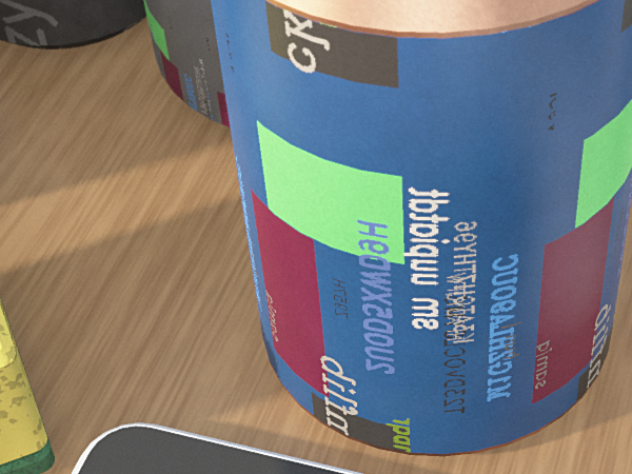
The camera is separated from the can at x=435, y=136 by 8 inches.
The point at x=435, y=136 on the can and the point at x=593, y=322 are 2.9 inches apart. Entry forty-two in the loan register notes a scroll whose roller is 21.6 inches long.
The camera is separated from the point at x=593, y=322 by 10.7 inches.
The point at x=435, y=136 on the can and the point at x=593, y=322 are 2.9 inches apart.
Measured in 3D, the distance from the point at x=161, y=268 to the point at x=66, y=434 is 2 inches.
